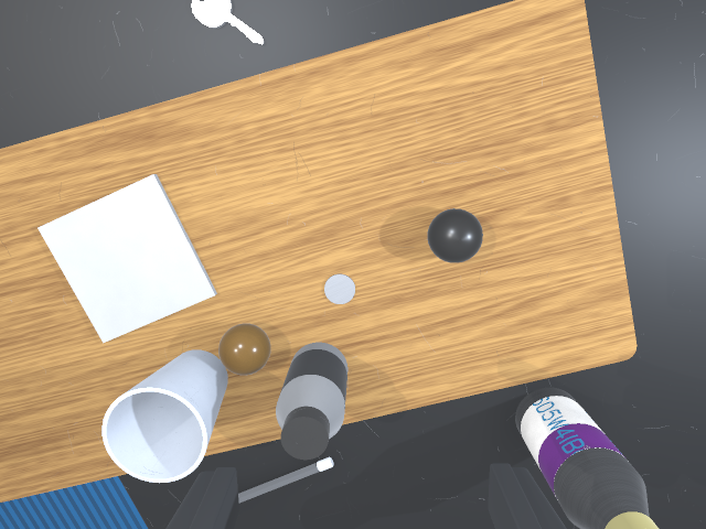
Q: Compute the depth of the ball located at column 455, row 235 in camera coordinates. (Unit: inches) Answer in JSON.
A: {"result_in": 13.4}
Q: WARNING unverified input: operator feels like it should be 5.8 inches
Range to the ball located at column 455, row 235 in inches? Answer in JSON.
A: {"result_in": 13.4}
